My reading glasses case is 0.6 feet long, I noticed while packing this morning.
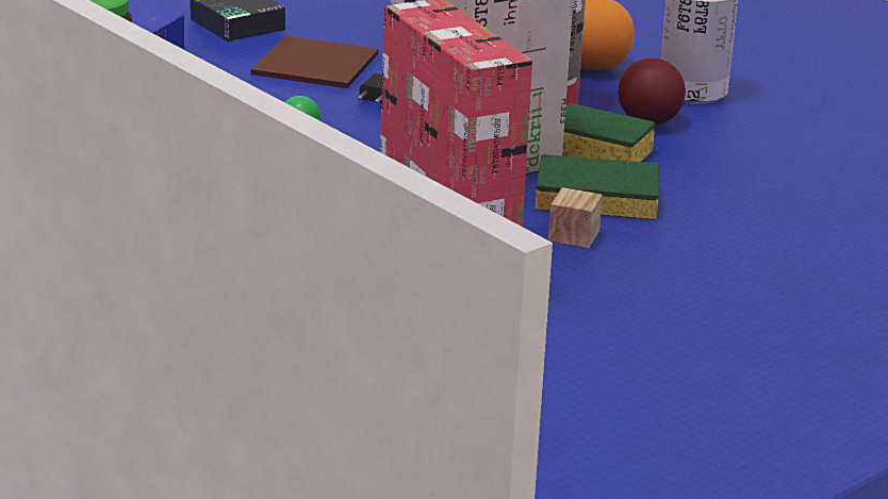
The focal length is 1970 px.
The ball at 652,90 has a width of 0.2 feet.
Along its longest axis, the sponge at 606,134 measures 0.3 feet.
